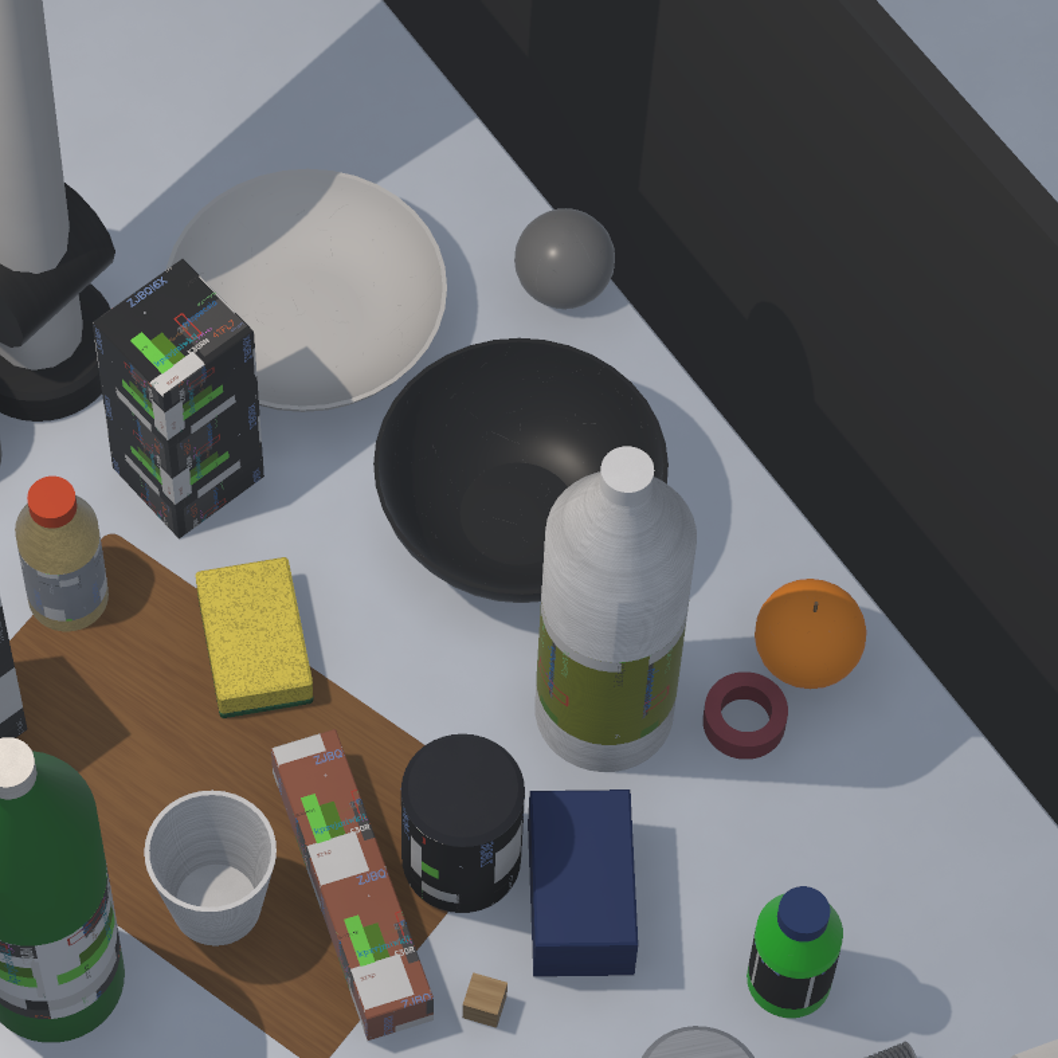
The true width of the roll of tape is 0.05 m.
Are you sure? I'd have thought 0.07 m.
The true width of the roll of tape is 0.05 m.
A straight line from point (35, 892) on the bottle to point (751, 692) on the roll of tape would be 0.53 m long.
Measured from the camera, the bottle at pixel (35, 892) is 2.18 m away.
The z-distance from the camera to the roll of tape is 2.46 m.
